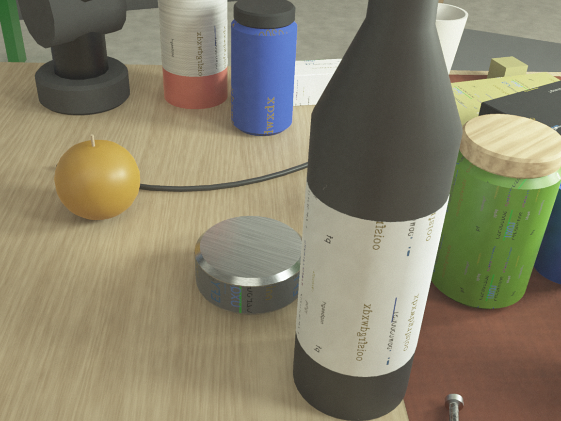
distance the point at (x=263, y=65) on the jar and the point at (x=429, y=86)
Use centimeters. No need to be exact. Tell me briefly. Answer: That's roughly 38 cm.
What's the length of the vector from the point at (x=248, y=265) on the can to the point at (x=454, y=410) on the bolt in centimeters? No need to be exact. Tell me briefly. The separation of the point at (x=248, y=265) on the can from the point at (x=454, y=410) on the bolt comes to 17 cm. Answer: Straight line: 17 cm.
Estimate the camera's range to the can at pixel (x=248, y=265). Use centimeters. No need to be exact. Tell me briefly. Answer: Depth: 48 cm.
